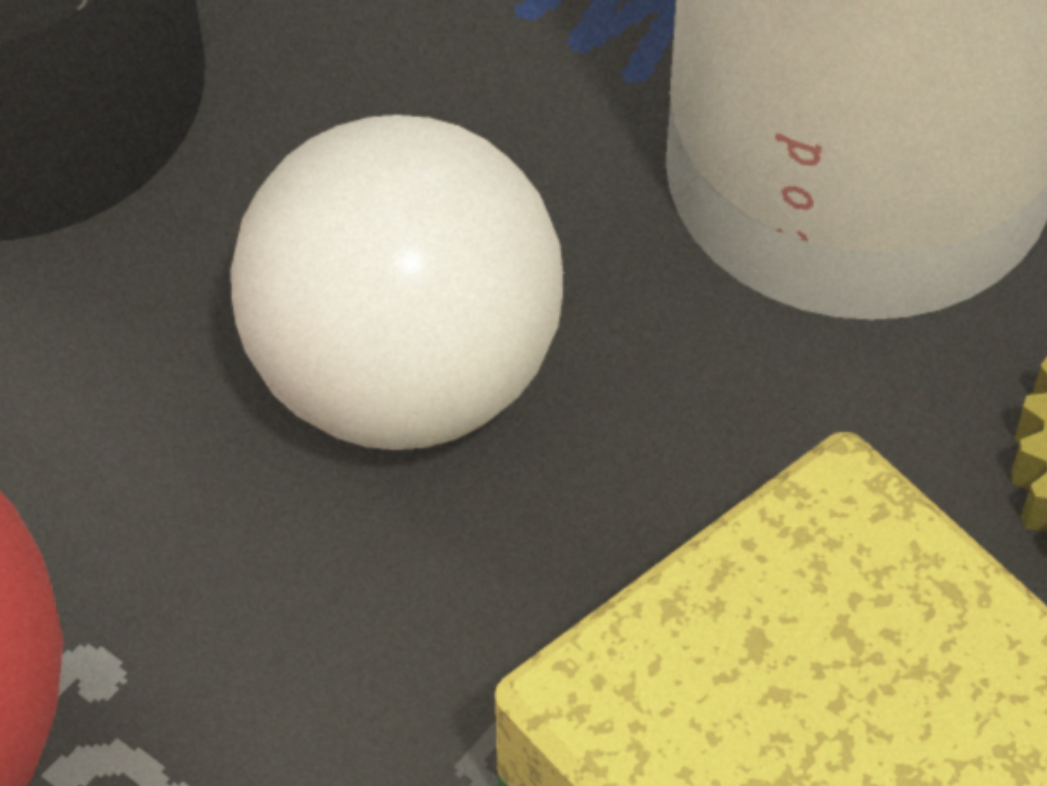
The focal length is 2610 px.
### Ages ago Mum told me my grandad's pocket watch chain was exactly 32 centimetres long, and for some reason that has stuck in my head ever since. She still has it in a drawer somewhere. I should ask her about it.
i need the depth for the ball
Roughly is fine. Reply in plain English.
Its depth is about 32 centimetres.

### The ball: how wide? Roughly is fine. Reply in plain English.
I'd estimate 4 centimetres.

